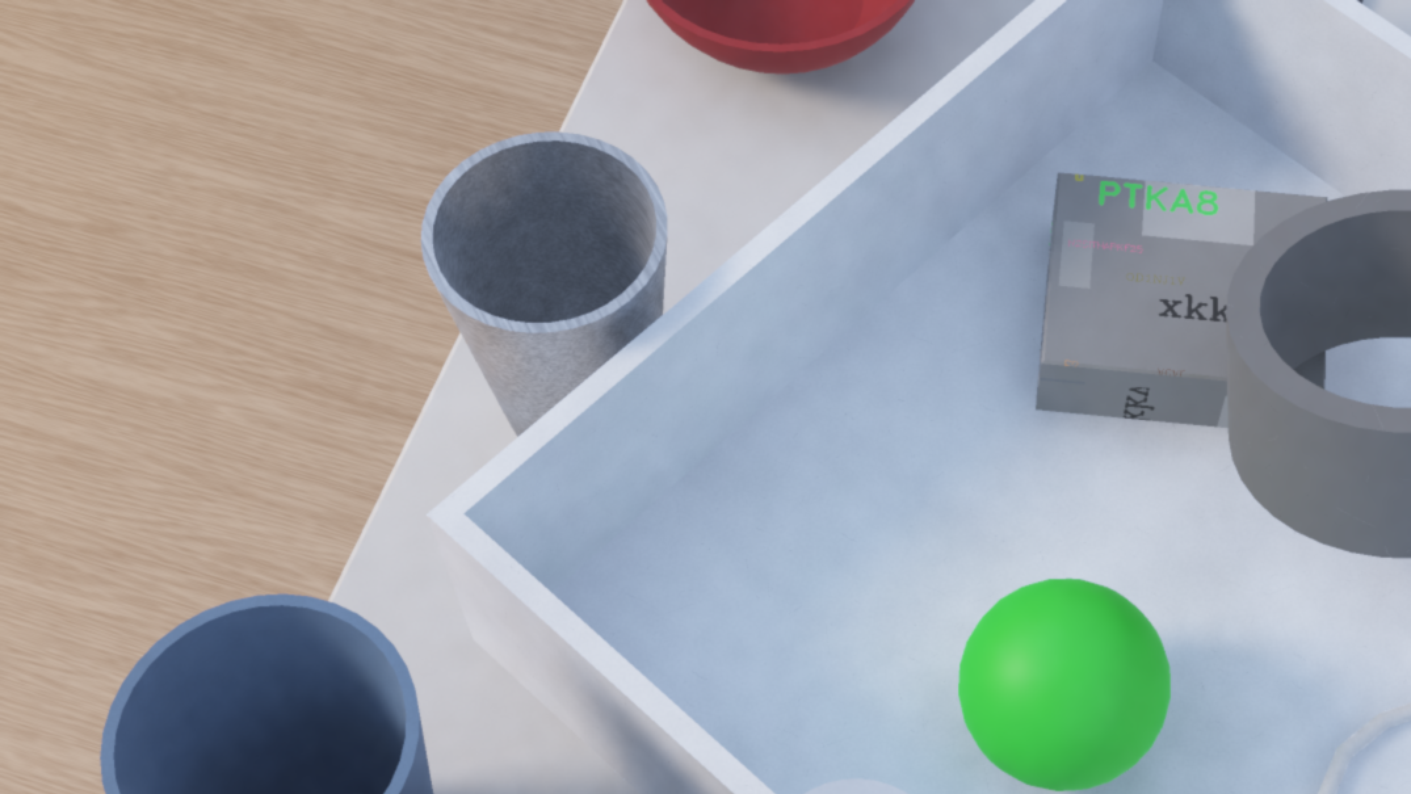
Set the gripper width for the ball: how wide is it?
5.5 cm
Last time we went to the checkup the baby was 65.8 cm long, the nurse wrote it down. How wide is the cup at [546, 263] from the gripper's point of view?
6.4 cm
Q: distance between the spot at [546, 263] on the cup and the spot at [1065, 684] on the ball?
20.4 cm
